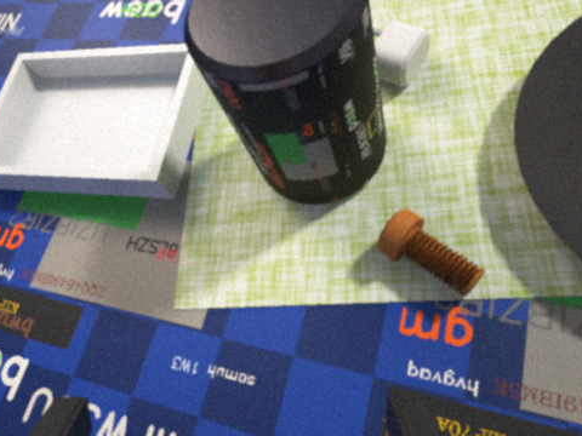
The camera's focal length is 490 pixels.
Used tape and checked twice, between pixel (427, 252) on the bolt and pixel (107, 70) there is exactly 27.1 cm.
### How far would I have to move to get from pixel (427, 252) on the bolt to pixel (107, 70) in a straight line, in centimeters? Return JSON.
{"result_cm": 27.1}

